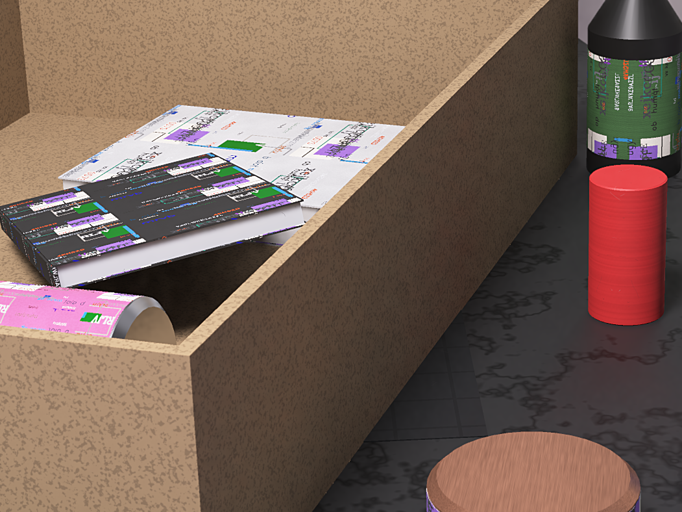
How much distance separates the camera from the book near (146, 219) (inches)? About 39.1 inches
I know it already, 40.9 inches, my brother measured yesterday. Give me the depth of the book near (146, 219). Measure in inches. 40.9 inches
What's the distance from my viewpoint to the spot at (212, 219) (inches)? About 39.6 inches
